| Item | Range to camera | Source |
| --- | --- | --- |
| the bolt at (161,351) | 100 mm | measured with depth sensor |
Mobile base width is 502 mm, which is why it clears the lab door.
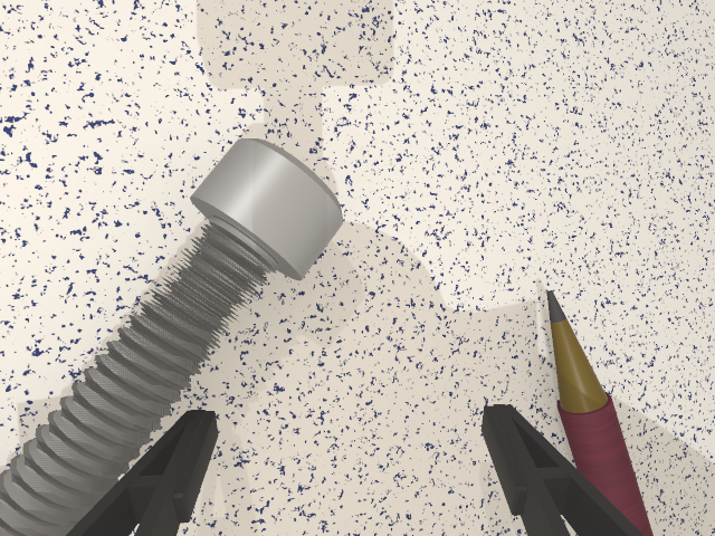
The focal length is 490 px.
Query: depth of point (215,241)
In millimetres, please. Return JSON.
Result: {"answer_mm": 107}
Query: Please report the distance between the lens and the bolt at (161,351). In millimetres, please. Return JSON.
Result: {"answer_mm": 100}
